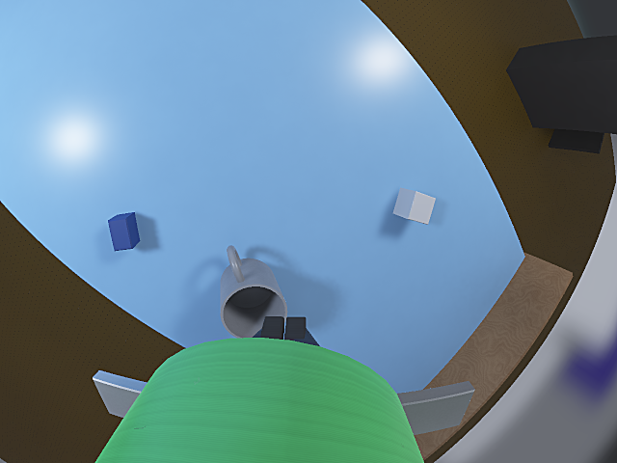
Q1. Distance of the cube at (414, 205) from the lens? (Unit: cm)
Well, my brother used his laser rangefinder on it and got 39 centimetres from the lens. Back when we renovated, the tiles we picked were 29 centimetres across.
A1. 39 centimetres

